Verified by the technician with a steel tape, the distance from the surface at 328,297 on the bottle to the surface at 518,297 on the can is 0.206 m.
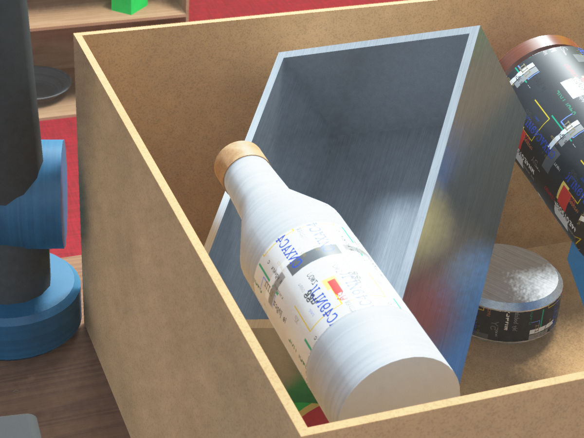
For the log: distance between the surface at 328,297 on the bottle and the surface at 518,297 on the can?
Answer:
Straight line: 0.206 m.
